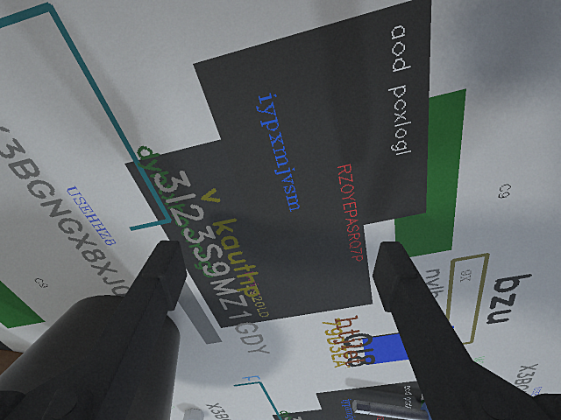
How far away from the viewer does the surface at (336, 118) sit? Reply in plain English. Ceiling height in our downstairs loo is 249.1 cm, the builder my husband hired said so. The camera depth at the surface at (336, 118) is 9.9 cm.
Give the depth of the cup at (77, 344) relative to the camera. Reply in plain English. The z-distance from the camera to the cup at (77, 344) is 12 cm.
